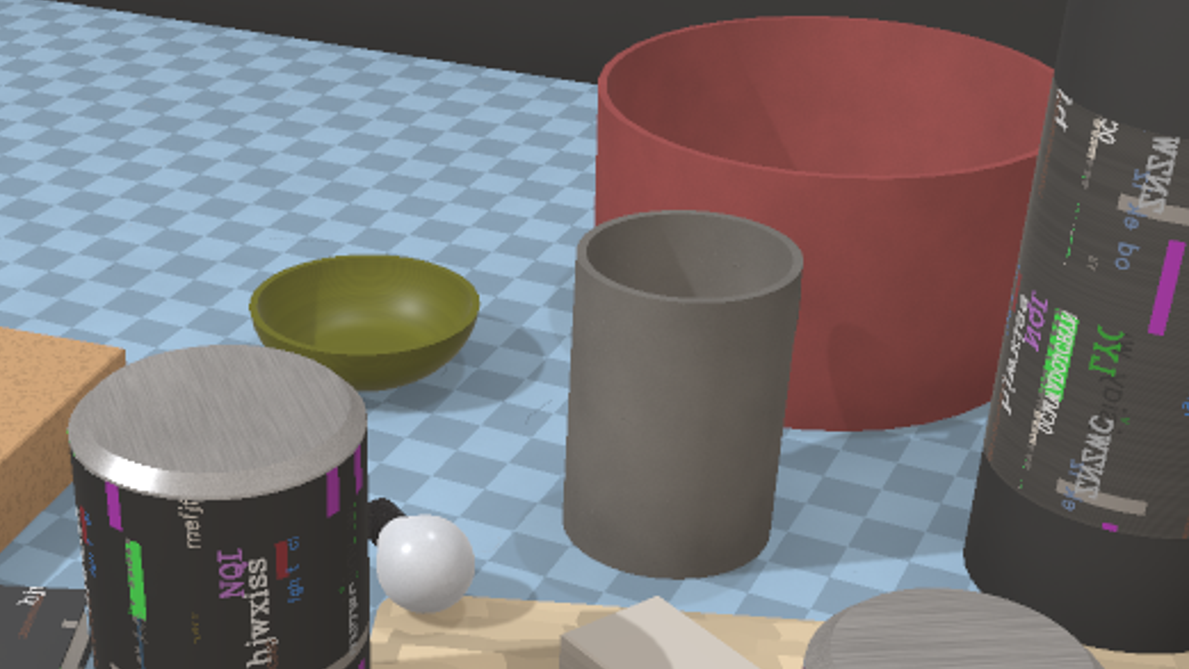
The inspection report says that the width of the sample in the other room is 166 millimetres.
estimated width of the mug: 65 millimetres.
